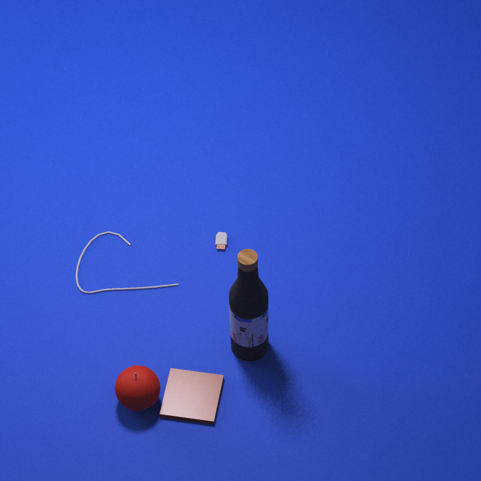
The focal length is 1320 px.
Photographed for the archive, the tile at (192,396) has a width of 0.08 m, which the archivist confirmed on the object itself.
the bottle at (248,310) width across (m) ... 0.05
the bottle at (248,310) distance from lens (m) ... 1.87
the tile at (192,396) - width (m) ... 0.08
